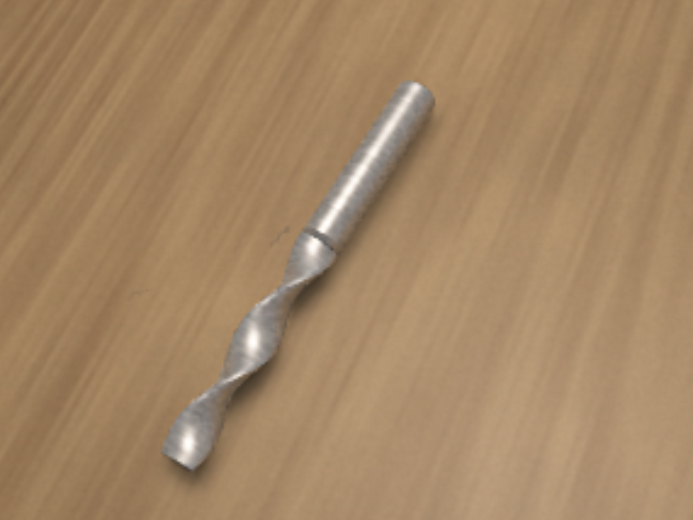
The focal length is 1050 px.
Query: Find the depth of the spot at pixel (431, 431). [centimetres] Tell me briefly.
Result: About 21.3 cm from the camera.
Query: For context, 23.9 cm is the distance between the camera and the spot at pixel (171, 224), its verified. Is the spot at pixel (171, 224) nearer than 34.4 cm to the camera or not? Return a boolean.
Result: true
